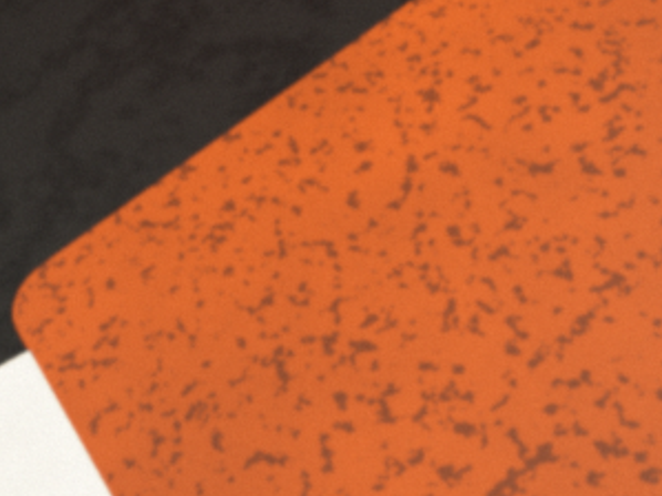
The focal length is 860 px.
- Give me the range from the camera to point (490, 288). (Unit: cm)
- Point (490, 288) sits about 17.3 cm away.
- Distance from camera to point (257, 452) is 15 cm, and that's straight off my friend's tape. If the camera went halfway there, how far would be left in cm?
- That comes to 7.5 cm.
